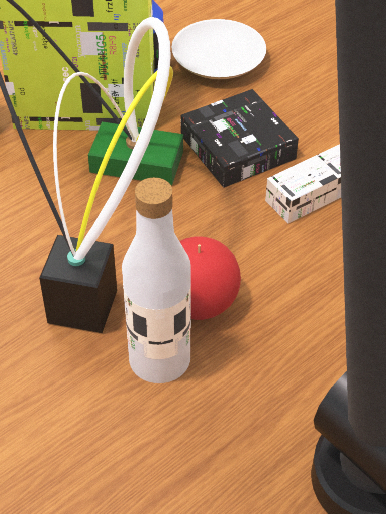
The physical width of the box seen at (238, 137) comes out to 0.107 m.
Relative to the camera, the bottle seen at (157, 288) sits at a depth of 0.828 m.
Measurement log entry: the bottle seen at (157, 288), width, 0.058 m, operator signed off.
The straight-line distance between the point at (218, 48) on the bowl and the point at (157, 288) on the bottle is 0.539 m.
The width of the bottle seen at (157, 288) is 0.058 m.
